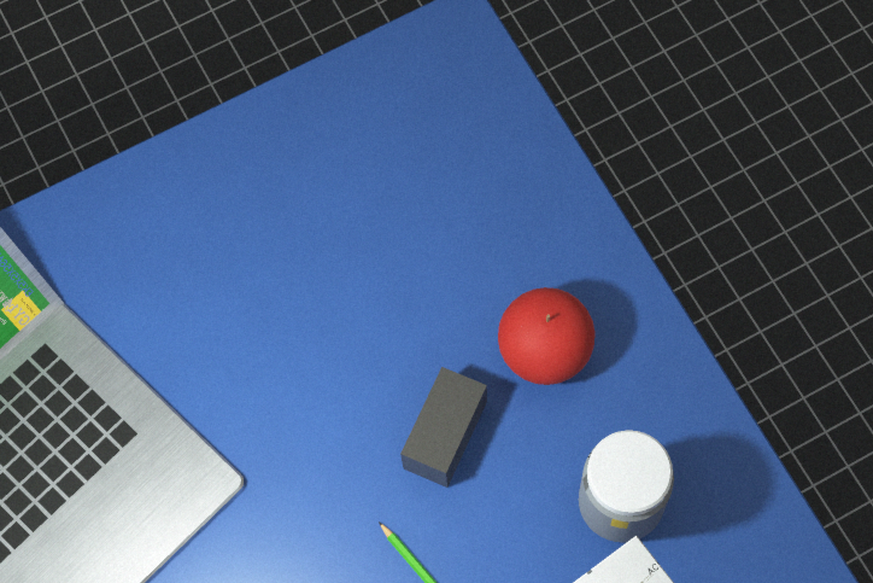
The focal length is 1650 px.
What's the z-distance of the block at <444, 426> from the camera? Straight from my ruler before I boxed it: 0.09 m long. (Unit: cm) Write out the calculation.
True span ≈ 9.0 cm (as stated)
Edge pixels: (421, 476), (467, 377)
Apparent span = √((467 - 421)² + (476 - 377)²) = 109 px
Distance = focal length × true span / apparent span = 1650 × 9.0 / 109 = 136.2 cm
